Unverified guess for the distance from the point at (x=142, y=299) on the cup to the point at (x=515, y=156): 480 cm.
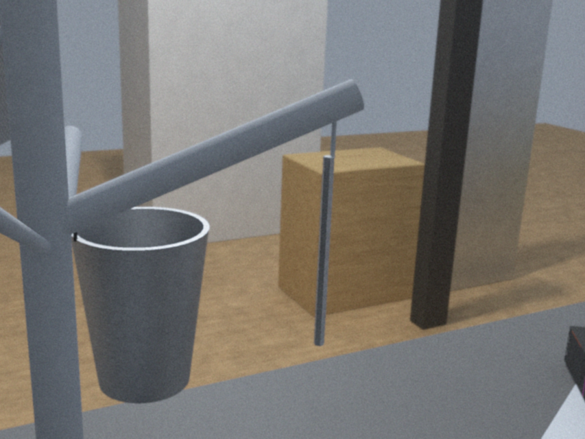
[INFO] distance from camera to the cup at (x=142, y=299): 37 cm
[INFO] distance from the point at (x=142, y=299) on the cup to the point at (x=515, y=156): 246 cm
